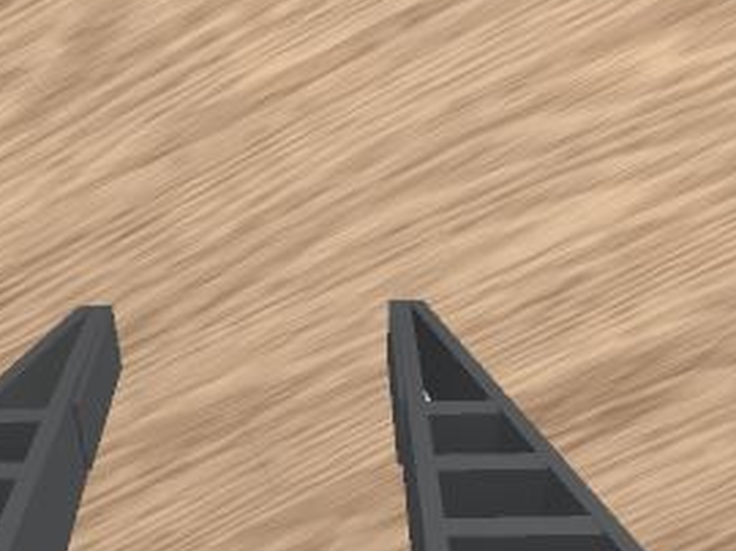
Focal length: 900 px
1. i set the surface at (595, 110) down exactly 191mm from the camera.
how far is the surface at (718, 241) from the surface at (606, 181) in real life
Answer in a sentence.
In the real scene, the surface at (606, 181) and the surface at (718, 241) are separated by 28mm, point to point.
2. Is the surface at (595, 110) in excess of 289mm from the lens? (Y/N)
N
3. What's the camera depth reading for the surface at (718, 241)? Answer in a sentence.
The depth of the surface at (718, 241) is 198mm.
